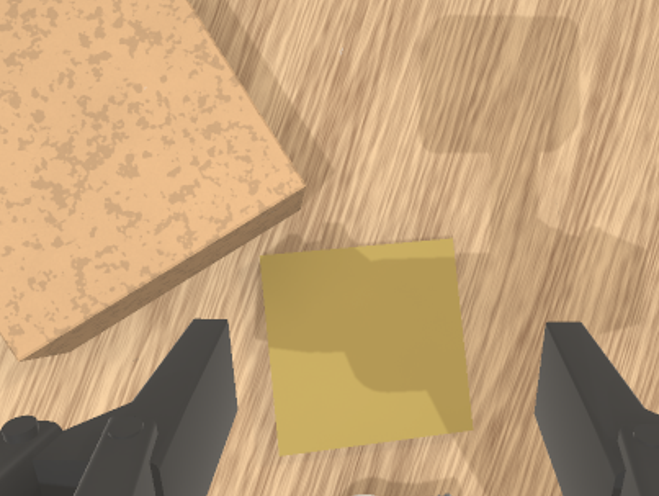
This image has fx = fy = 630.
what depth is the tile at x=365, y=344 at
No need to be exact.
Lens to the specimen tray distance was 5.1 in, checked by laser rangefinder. 10 in
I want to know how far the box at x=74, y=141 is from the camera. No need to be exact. 8 in
